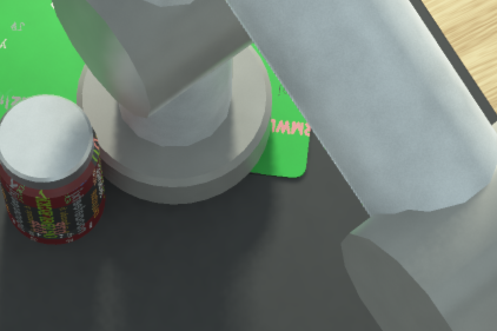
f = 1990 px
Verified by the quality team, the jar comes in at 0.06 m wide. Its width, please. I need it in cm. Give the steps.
True size ~ 6.0 cm (from the question)
Answer: 6.0 cm
